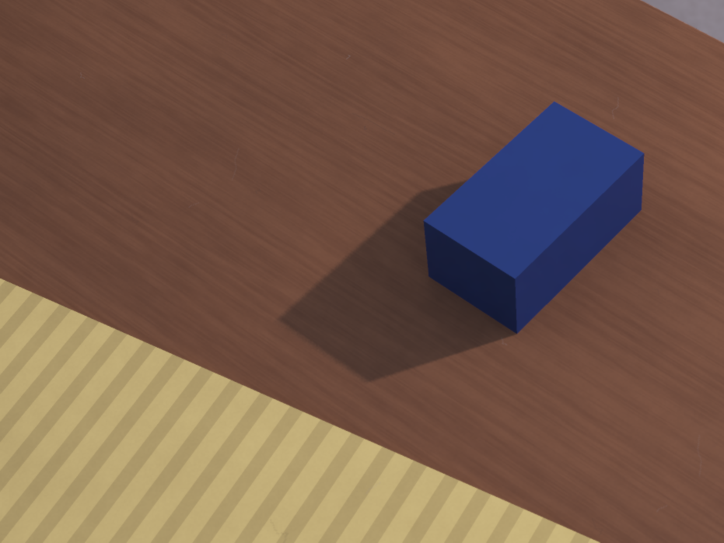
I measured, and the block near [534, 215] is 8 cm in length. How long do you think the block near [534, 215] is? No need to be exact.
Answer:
8 cm
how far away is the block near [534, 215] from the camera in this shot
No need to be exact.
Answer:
63 cm
